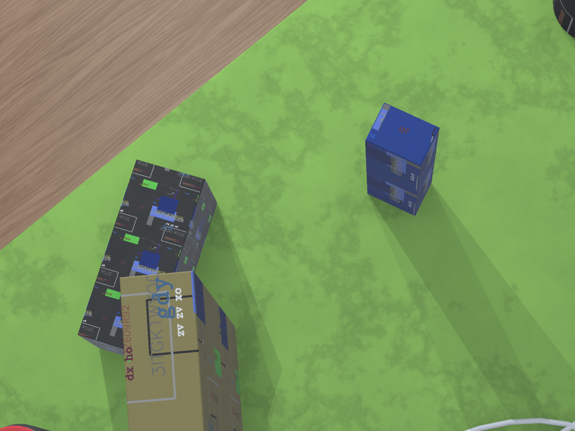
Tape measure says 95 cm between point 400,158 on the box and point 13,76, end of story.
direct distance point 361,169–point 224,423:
23.6 cm
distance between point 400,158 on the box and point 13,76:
95 cm
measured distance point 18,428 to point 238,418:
14.6 cm
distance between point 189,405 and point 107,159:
96.2 cm
